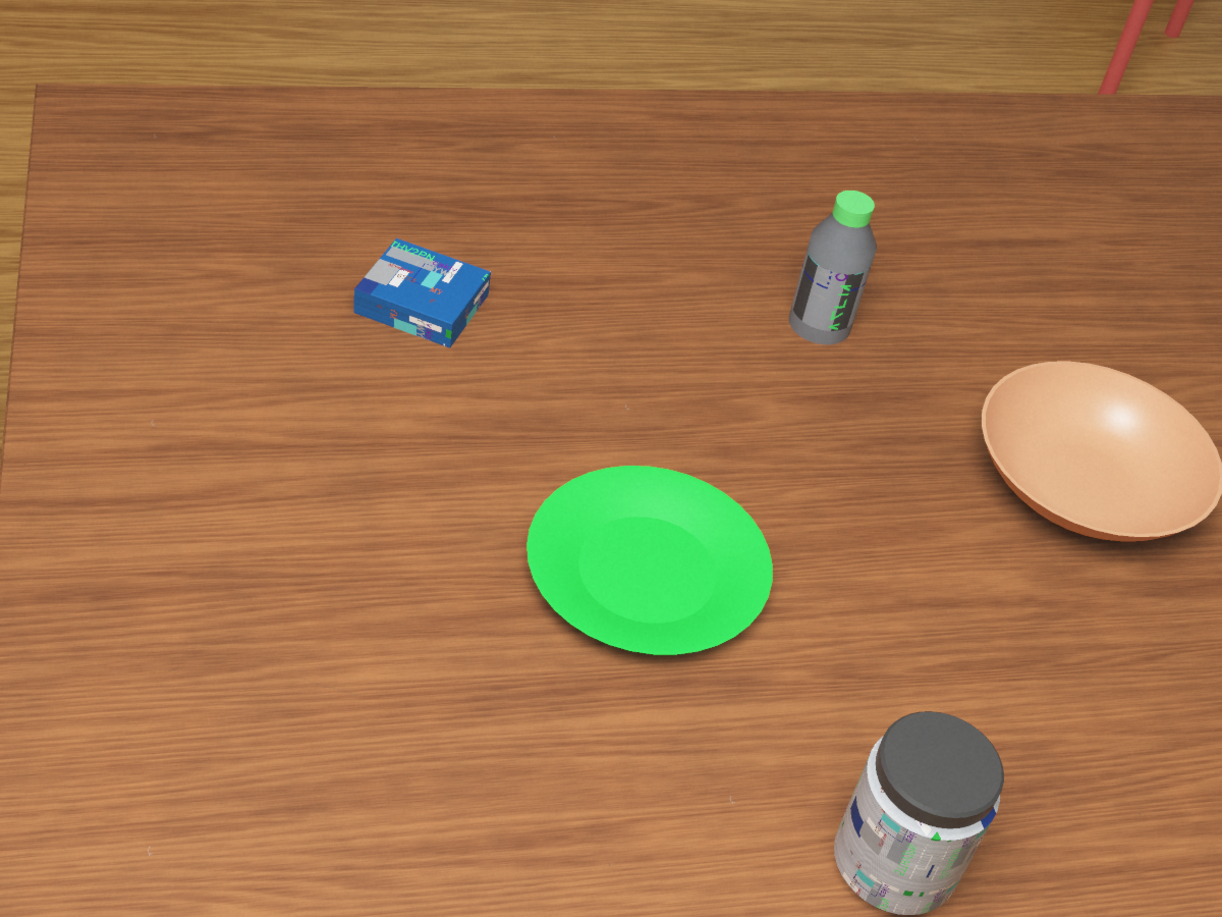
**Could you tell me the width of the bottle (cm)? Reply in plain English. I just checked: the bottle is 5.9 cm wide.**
For the bottle, the width is 5.9 cm.

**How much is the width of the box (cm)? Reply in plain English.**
The width across the box works out to 10.4 cm.

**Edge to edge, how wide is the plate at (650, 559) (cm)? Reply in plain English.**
Measured across, the plate at (650, 559) comes to 19.5 cm.

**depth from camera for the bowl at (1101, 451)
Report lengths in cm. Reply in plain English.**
The distance between the lens and the bowl at (1101, 451) is 150.1 cm.

